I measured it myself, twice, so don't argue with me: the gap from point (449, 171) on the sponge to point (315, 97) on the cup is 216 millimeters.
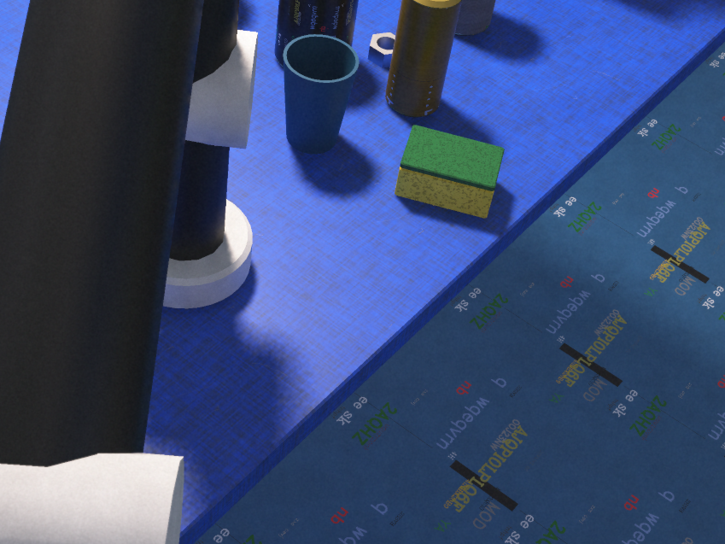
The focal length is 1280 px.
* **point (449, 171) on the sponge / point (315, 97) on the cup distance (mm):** 216
